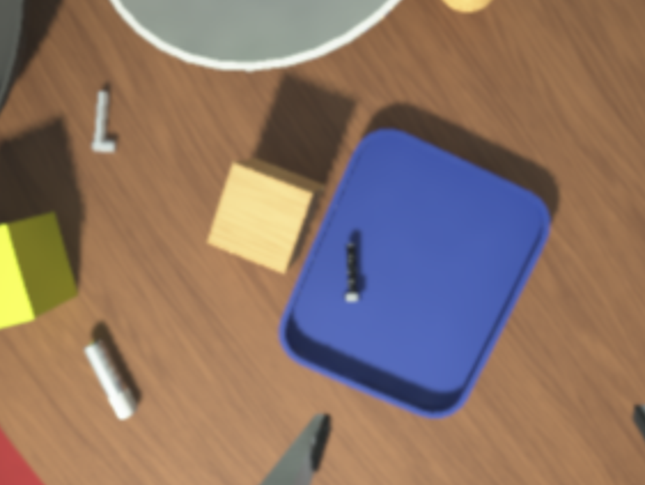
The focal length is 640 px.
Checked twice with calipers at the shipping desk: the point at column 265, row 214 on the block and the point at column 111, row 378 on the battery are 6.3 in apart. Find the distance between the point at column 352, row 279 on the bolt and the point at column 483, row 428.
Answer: 4.9 in
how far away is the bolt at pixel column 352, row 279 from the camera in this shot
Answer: Depth: 14 in.
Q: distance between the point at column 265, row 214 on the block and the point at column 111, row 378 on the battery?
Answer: 6.3 in
